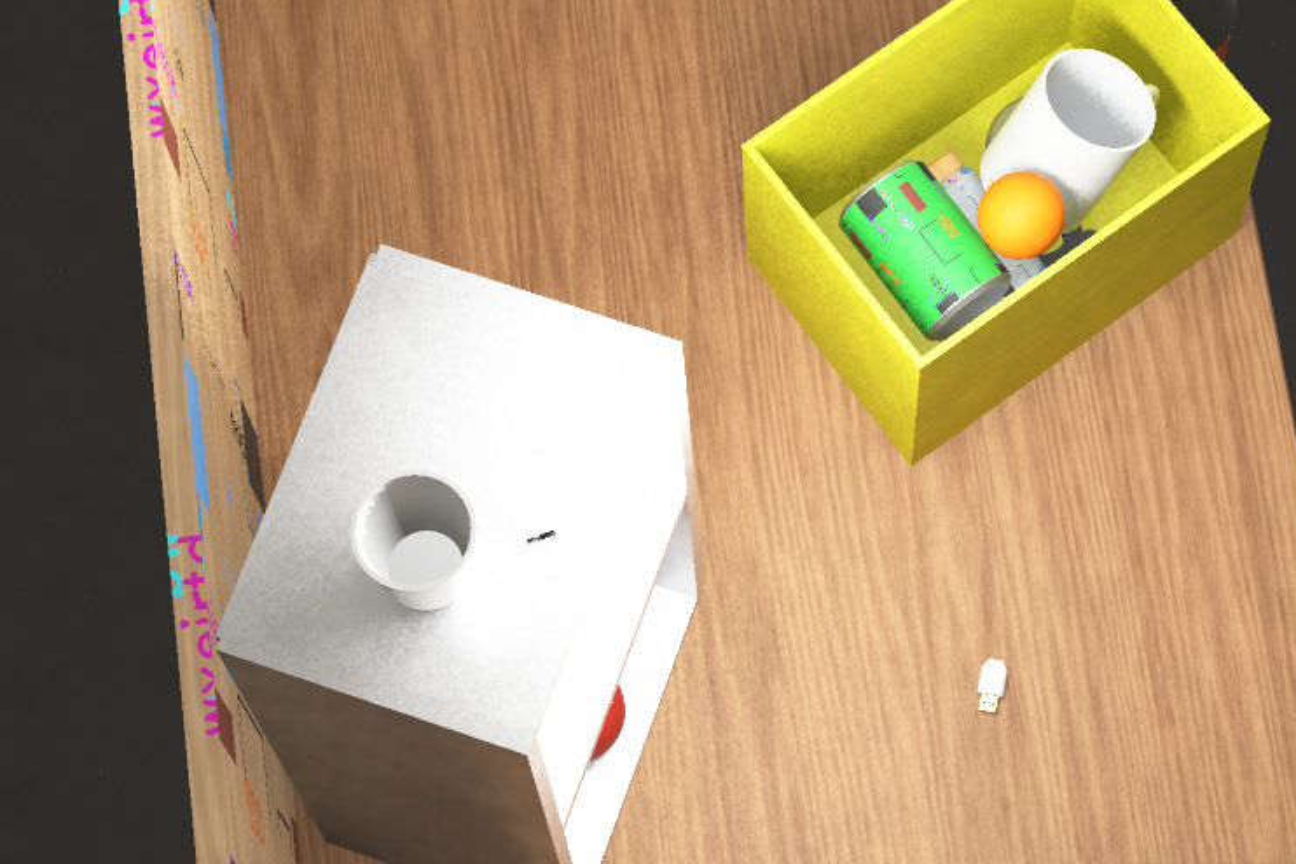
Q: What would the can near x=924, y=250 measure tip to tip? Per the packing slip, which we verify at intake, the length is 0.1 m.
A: 0.1 m
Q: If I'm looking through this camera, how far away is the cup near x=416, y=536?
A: 1.9 m
